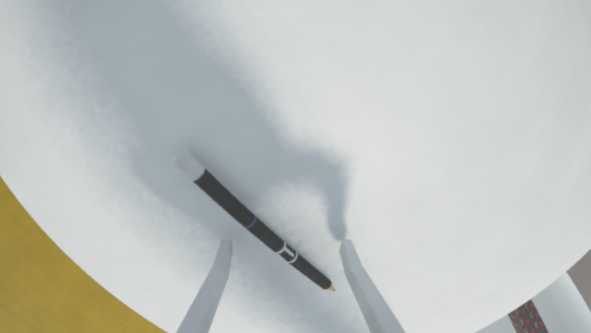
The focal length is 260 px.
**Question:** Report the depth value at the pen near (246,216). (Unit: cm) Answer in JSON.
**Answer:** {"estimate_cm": 12.6}

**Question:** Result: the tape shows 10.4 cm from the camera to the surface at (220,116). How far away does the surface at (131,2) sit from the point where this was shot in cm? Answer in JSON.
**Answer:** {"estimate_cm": 7.3}

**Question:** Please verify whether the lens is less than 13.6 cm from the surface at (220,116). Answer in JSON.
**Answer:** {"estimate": true}

